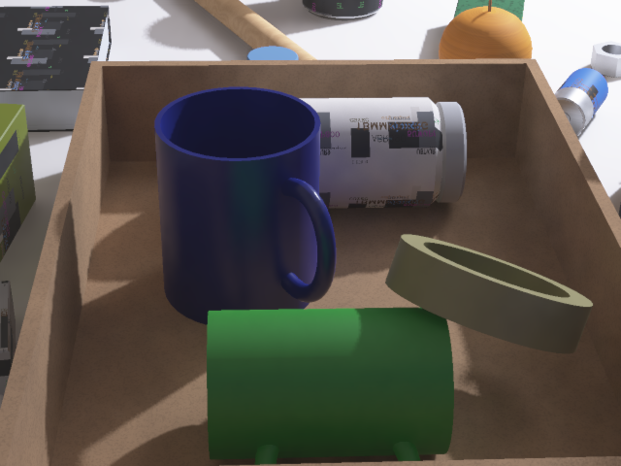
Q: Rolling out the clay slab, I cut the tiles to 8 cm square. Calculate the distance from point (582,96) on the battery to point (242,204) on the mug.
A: ~35 cm
